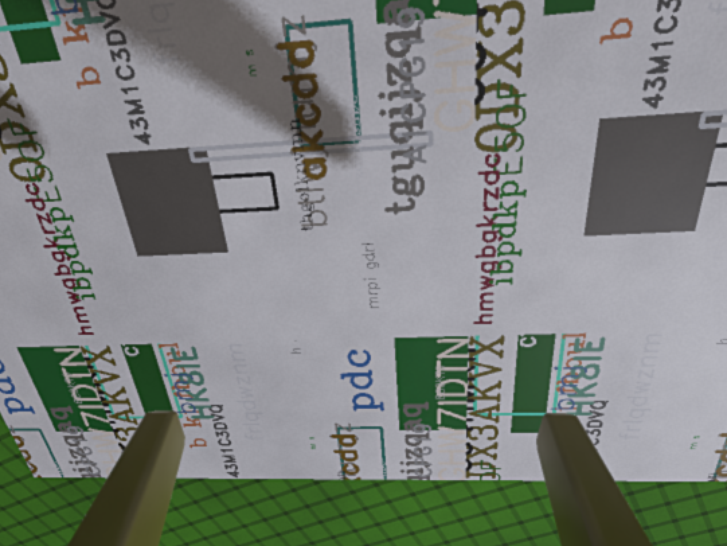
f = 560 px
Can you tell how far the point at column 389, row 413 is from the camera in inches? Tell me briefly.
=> Close to 8.3 in.
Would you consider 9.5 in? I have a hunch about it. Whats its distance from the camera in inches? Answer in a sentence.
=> It's about 8.3 in away.
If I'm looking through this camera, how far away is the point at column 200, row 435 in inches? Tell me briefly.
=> Estimated at 8.8 in.
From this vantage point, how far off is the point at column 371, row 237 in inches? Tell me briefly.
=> Roughly 7 in from the viewpoint.
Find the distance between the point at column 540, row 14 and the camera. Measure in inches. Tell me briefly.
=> 5.7 in, roughly.
